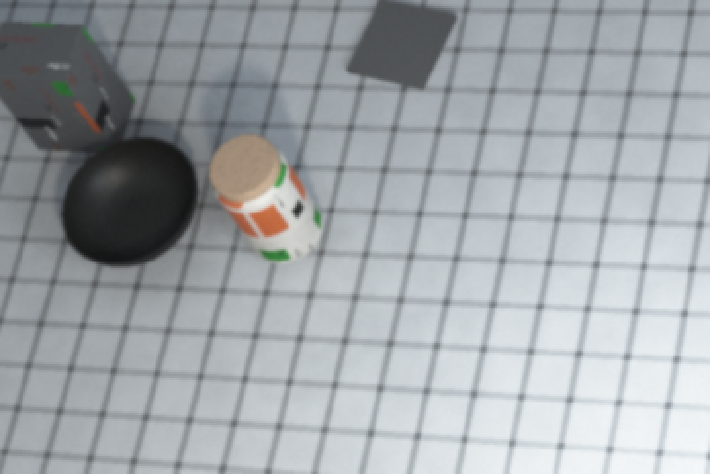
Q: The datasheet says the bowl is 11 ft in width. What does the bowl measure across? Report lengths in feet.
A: It looks closer to 0.5 ft, so I'd double-check that 11 ft.
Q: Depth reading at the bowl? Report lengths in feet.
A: 11.1 ft.
